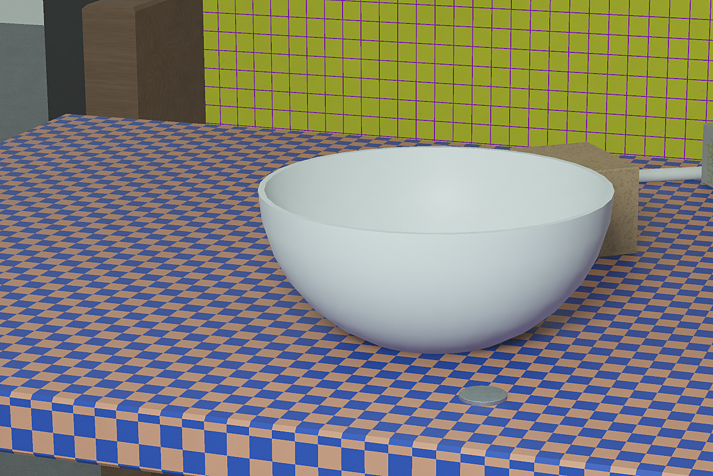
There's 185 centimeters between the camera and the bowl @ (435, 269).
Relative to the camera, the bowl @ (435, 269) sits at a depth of 185 centimeters.
